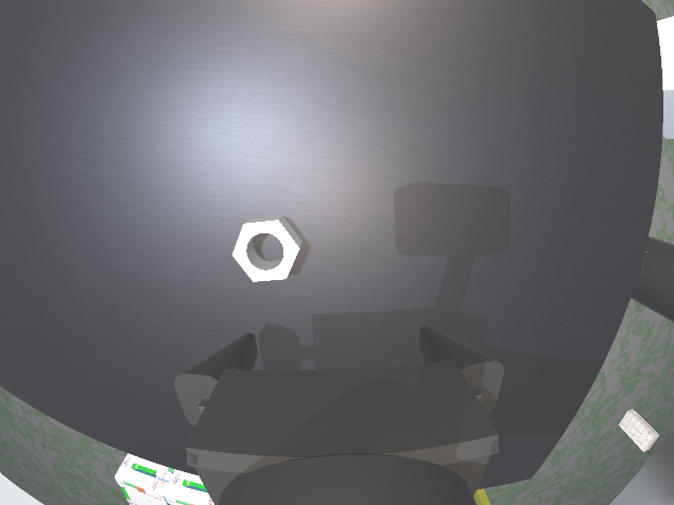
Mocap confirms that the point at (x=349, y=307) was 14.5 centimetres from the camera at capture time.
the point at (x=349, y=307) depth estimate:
14.5 centimetres
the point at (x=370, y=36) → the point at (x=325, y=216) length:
8.3 centimetres
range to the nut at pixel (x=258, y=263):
13 centimetres
